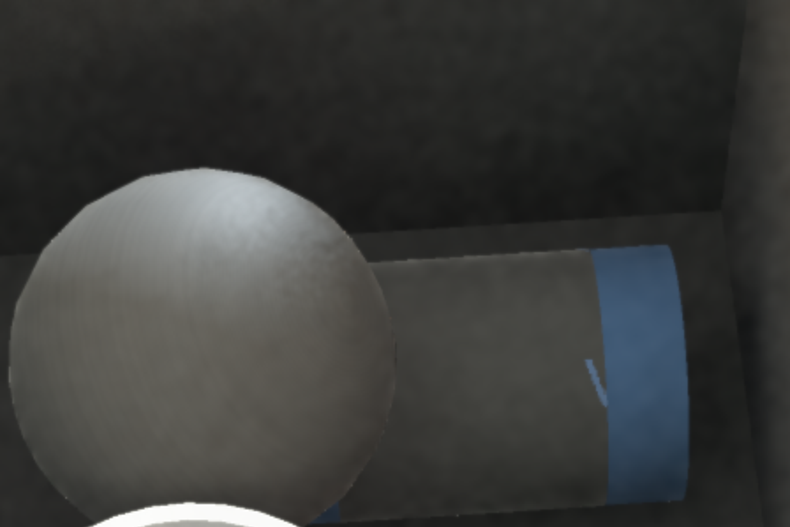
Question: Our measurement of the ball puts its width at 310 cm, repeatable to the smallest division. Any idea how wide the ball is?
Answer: 310 cm can't be right. It looks like about 6.5 cm.

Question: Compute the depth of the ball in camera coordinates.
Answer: 46.3 cm, roughly.

